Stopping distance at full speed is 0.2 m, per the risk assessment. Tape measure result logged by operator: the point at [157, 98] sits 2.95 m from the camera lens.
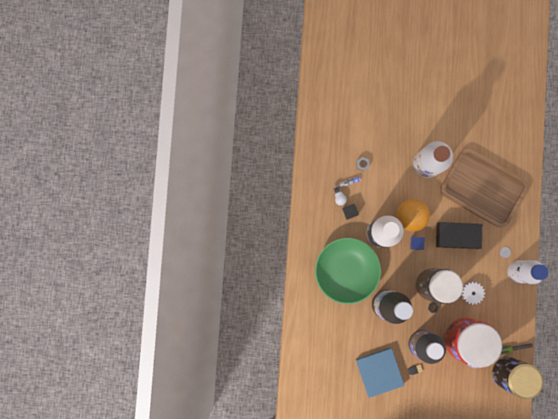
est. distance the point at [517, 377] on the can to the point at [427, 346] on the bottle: 0.21 m
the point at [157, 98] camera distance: 2.95 m
